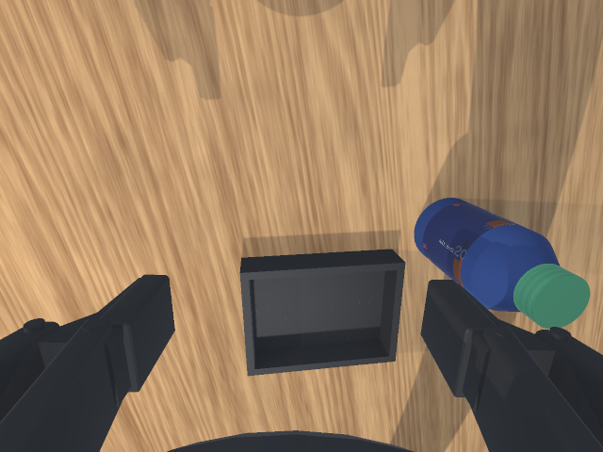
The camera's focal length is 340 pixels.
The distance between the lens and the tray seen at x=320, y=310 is 0.27 metres.
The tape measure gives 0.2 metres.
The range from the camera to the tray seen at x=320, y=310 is 0.2 metres.
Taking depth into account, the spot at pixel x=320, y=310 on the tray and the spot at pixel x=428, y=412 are 0.123 metres apart.
